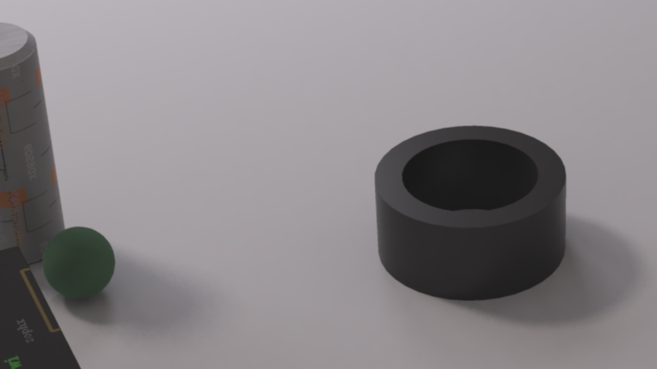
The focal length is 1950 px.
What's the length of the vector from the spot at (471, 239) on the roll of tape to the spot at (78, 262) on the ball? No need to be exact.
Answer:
21 centimeters
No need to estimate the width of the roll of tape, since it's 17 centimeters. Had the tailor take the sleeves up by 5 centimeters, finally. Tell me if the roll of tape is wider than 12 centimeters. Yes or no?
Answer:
yes
